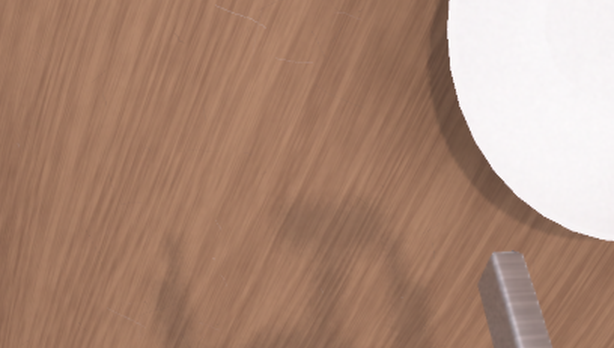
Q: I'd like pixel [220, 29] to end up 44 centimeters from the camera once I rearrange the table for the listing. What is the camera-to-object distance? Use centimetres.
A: About 33 centimeters
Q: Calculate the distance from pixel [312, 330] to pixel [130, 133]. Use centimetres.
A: About 16.1 centimeters
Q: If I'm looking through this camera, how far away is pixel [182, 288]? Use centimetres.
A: About 38.2 centimeters
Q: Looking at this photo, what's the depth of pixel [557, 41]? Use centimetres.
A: About 30.6 centimeters
